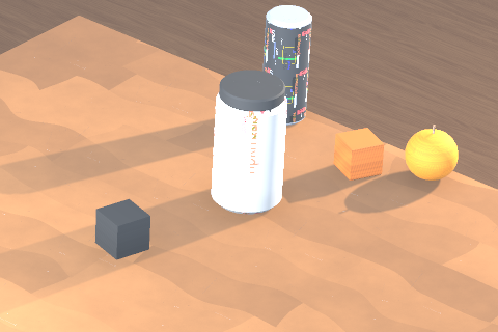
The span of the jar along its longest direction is 0.16 metres.
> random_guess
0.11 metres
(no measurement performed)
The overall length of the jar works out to 0.16 metres.
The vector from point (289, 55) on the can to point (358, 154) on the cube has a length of 0.15 metres.
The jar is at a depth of 3.46 metres.
